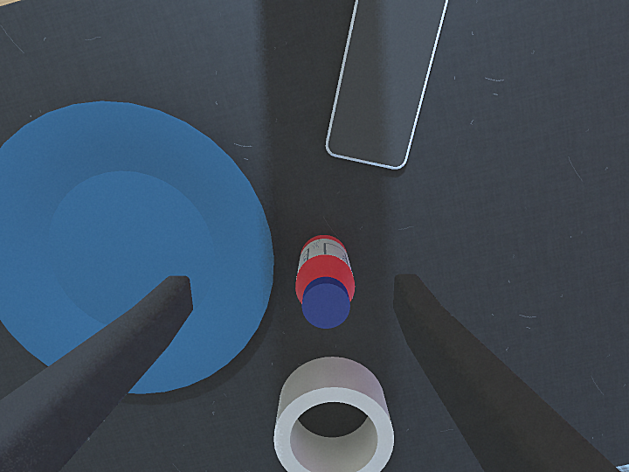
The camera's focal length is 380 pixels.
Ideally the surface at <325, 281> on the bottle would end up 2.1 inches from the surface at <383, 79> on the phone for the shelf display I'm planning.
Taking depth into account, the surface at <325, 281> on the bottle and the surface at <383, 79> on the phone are 6.8 inches apart.
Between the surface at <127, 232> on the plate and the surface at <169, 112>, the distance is 4.3 inches.
